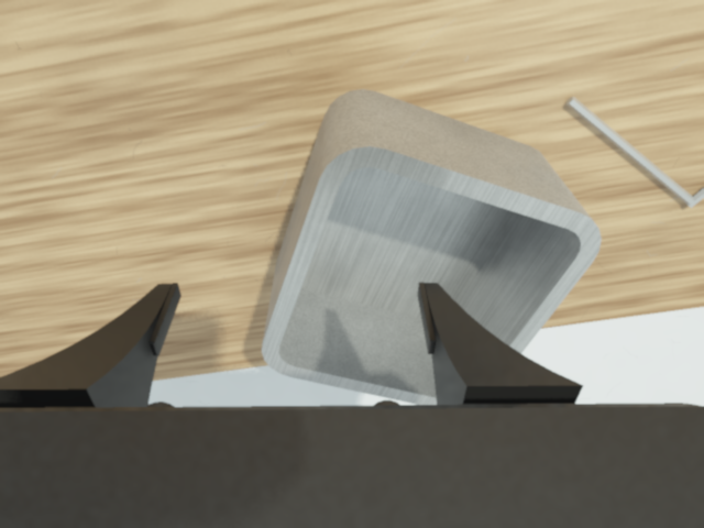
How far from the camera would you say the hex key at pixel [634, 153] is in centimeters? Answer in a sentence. The hex key at pixel [634, 153] is at a depth of 18.8 cm.
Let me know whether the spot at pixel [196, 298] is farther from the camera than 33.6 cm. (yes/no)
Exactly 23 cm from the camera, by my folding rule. no
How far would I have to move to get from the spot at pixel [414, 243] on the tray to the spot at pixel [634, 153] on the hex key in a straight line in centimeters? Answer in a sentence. As the crow flies, the spot at pixel [414, 243] on the tray to the spot at pixel [634, 153] on the hex key is 8.9 cm.
